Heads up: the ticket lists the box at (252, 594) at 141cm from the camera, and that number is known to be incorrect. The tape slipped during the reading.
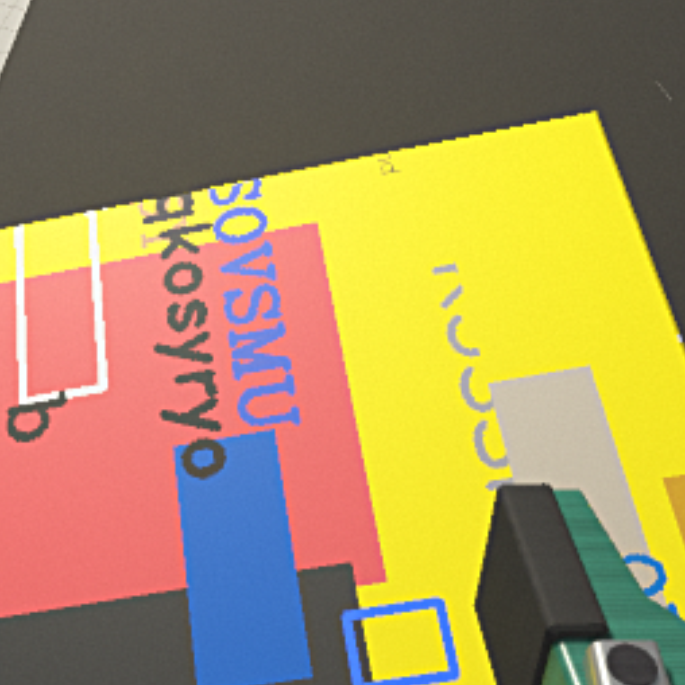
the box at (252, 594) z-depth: 18cm
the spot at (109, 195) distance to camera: 30cm
